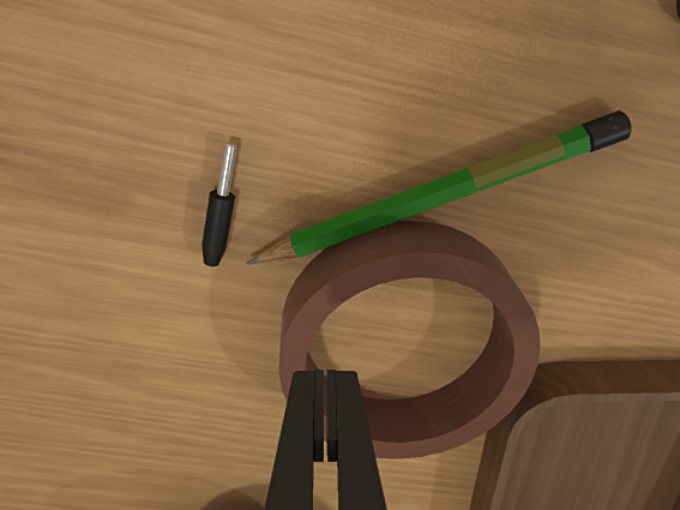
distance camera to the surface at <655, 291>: 8.5 in
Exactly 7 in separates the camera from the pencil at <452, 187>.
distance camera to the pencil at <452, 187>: 7 in
